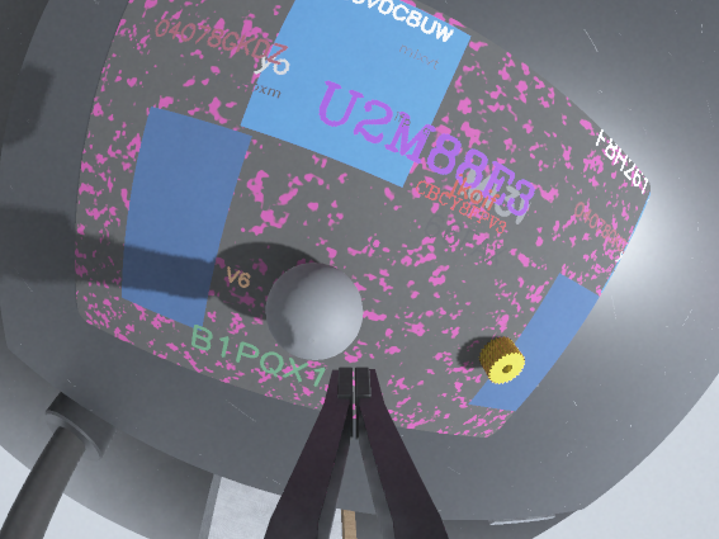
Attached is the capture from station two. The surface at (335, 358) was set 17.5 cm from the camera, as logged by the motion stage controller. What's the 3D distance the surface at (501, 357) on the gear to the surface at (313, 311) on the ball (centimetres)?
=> 11.5
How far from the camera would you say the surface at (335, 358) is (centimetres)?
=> 17.5
